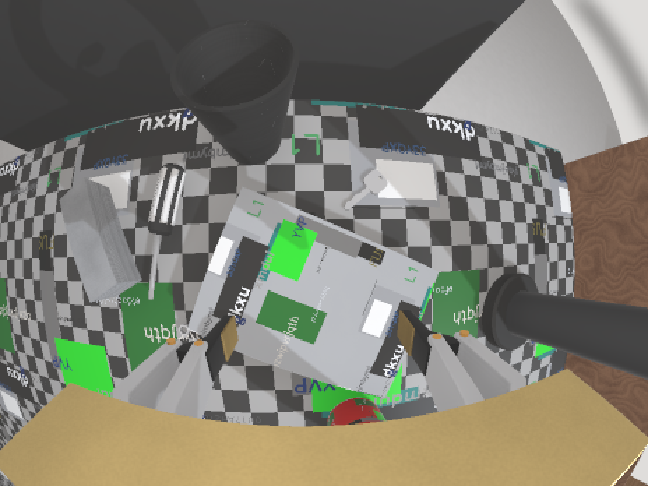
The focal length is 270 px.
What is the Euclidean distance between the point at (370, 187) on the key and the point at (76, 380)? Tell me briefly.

39.4 centimeters or so.

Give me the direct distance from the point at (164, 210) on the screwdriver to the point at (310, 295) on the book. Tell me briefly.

About 13.9 centimeters apart.

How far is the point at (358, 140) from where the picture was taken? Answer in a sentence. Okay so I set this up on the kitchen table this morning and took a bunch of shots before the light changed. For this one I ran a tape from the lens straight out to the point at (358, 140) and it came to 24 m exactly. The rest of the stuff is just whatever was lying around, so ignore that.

That 24 m doesn't fit this picture. I'd estimate 24 centimeters.

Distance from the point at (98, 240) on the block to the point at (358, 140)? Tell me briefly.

Roughly 24.9 centimeters in a straight line.

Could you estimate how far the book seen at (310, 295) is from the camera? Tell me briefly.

Roughly 19.6 centimeters.

